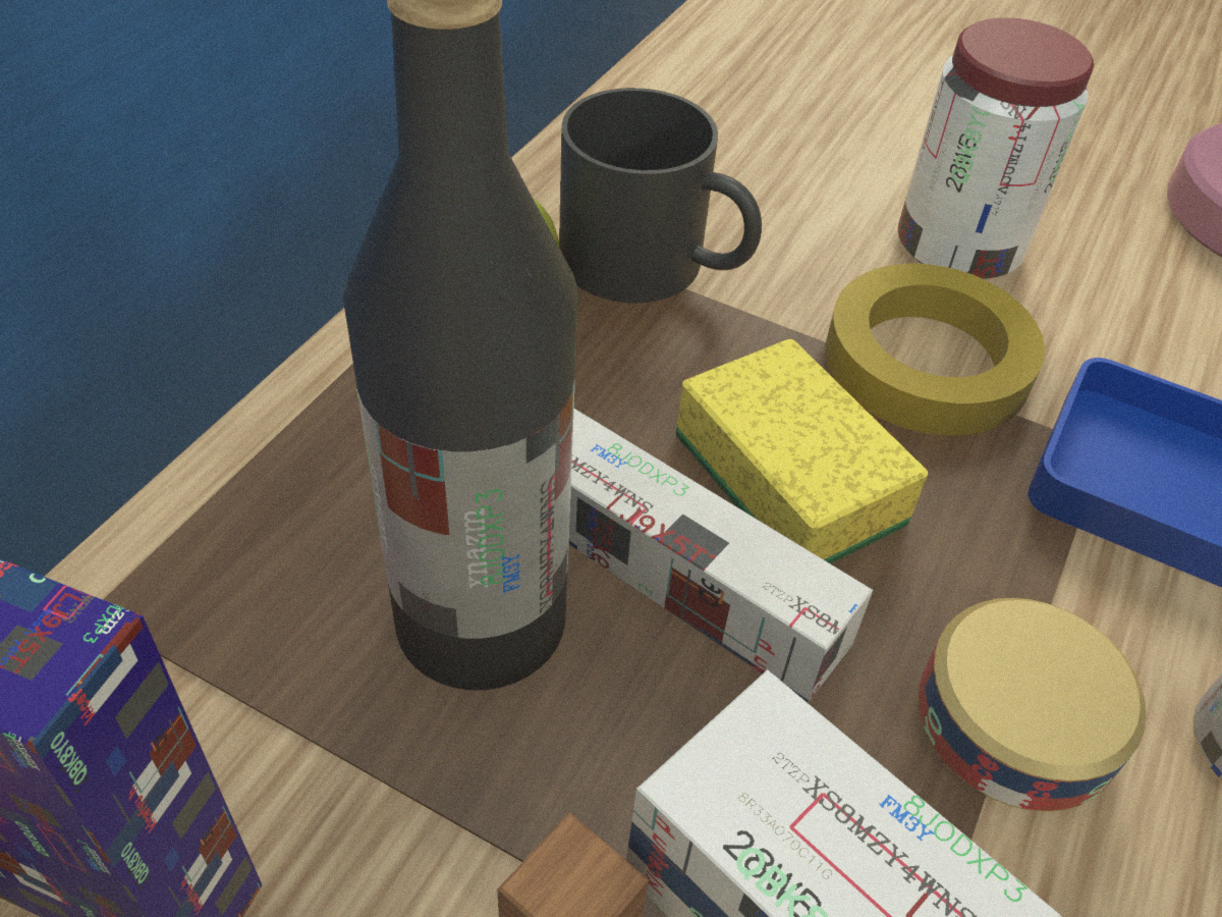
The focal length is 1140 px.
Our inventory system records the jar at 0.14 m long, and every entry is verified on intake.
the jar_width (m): 0.08
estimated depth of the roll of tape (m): 0.58
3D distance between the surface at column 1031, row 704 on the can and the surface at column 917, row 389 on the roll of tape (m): 0.19
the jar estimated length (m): 0.14
